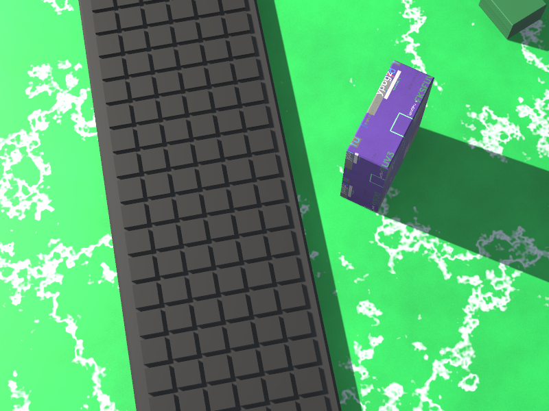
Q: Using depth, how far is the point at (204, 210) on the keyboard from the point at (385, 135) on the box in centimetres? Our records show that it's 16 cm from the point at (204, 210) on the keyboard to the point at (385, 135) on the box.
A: 16
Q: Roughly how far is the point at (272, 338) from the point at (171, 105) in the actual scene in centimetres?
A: 20.8
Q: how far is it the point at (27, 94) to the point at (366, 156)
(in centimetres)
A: 30.4
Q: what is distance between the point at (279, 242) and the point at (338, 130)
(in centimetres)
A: 11.4
